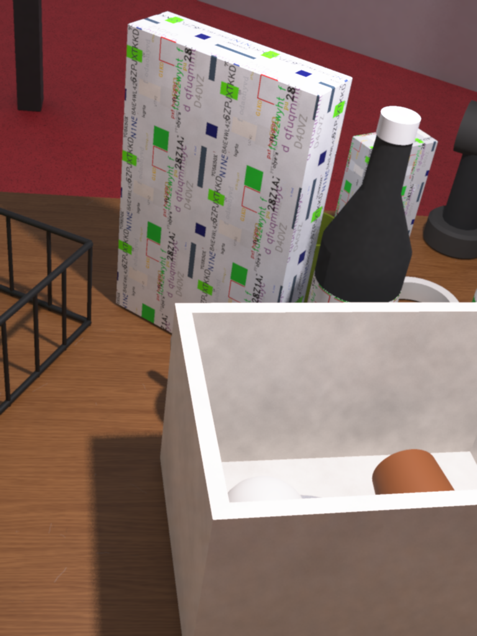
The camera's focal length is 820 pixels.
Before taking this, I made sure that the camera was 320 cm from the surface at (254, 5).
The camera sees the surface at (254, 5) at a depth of 320 cm.
